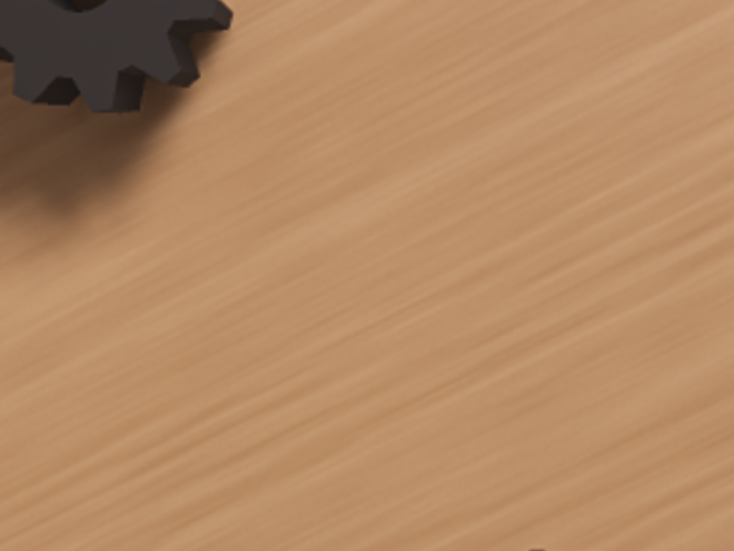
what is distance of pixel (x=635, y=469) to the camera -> 149 millimetres
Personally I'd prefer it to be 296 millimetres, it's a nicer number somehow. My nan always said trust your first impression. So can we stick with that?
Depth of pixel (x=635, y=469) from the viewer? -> 149 millimetres
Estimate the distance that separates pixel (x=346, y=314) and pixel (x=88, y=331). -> 36 millimetres
